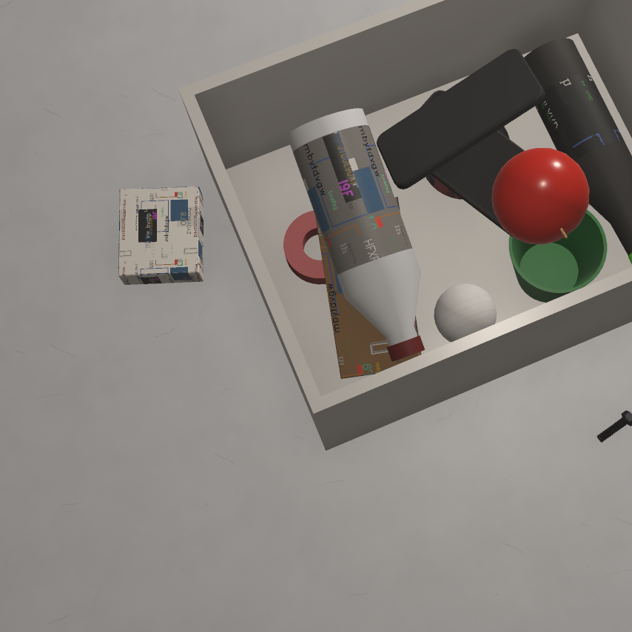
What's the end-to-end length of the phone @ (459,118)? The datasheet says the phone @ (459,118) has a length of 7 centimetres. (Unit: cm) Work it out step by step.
Physical size = 7.0 cm (as stated)
There's nothing to calculate: the length is 7.0 cm.
